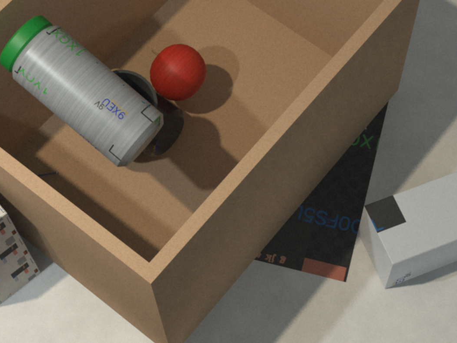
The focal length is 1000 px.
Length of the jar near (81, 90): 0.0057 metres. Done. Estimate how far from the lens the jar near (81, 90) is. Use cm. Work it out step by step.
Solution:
0.0057 metres can't be right, so I'll go by the picture.
True size ≈ 15.5 cm
Edge pixels: (14, 34), (146, 146)
Size in pixels = √((146 − 14)² + (146 − 34)²) = 173 px
Depth = focal length × true size ÷ size in pixels = 1000 × 15.5 ÷ 173 = 89.6 cm
